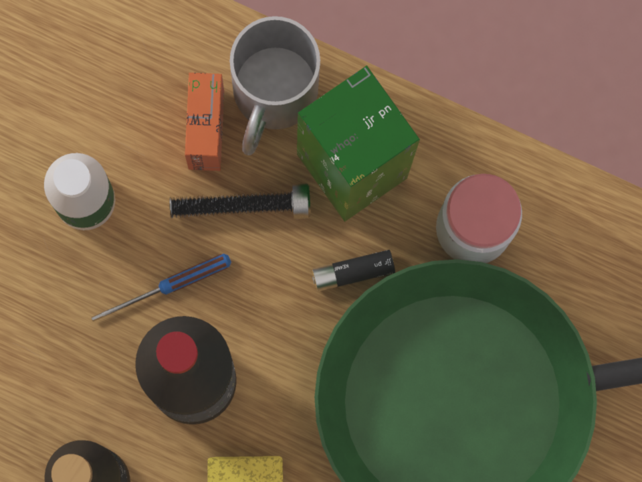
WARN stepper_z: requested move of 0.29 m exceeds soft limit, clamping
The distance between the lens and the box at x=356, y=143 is 1.83 m.
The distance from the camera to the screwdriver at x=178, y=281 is 2 m.
